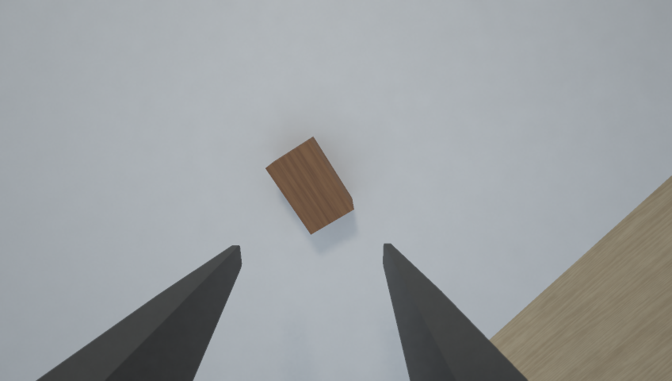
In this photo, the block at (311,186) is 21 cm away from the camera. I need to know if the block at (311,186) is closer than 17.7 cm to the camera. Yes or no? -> no
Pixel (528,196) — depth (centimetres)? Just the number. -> 24.1
